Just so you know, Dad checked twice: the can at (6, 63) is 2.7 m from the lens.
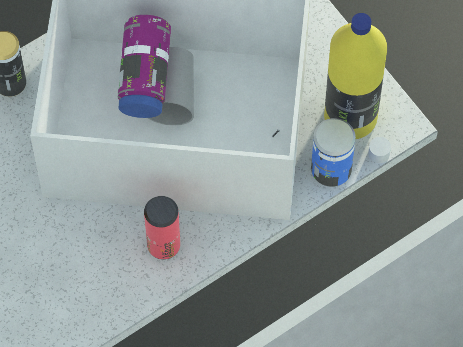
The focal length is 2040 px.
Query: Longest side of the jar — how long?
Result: 0.14 m.
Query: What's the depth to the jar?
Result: 2.66 m.
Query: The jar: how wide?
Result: 0.06 m.
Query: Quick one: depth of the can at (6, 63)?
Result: 2.7 m.
